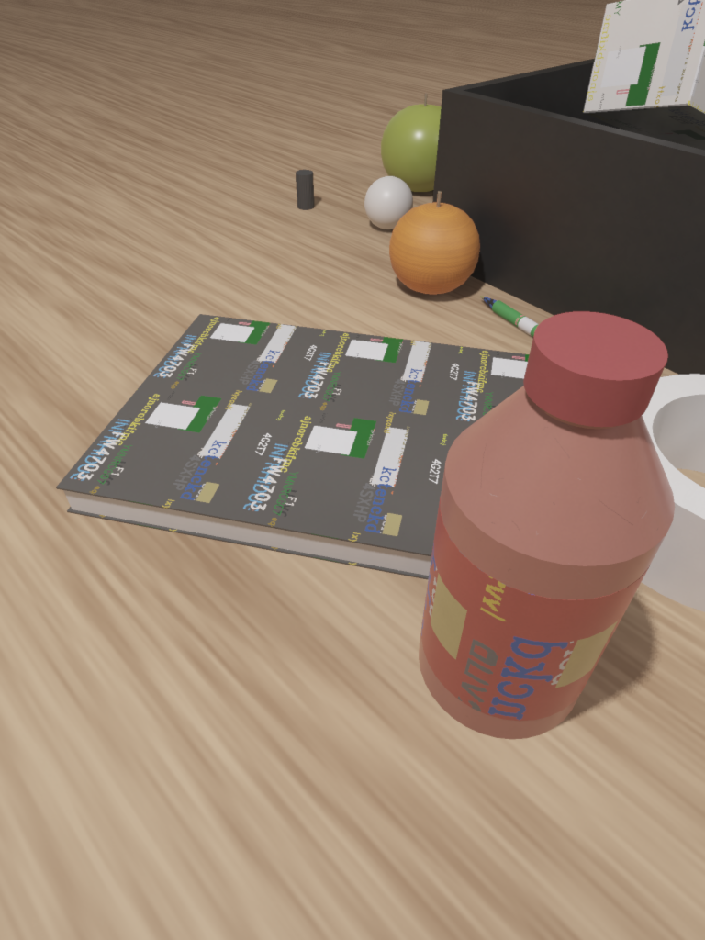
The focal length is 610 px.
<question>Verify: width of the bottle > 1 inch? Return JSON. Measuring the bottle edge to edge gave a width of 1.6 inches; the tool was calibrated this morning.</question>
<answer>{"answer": true}</answer>
